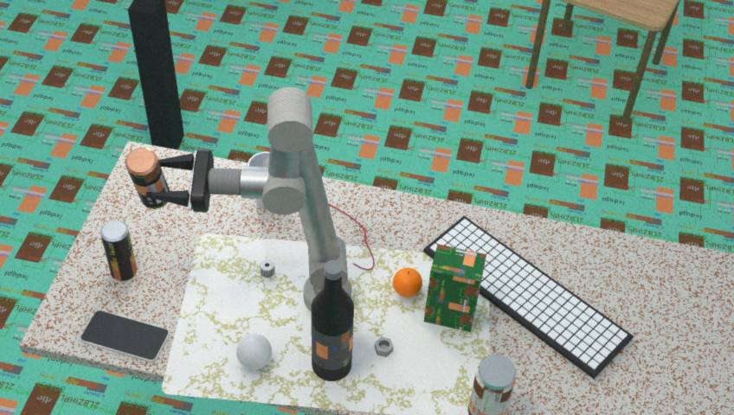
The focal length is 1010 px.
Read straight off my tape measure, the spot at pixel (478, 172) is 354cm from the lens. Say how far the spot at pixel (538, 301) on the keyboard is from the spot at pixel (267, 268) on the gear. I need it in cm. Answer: 55
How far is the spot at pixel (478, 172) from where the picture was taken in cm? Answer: 354
